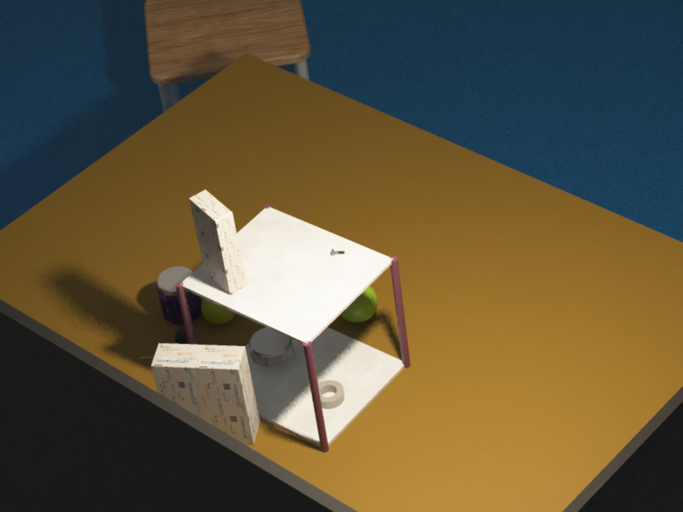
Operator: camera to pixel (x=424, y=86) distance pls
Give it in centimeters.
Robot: 564 cm
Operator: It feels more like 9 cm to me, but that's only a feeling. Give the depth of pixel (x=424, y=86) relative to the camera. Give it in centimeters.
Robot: 564 cm
